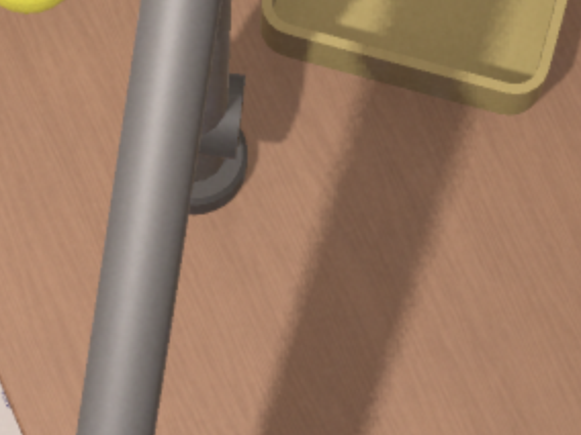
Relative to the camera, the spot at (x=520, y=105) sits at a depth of 2.54 m.
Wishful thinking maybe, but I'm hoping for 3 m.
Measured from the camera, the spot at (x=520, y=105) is 2.54 m away.
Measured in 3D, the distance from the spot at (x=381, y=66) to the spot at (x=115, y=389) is 0.59 m.
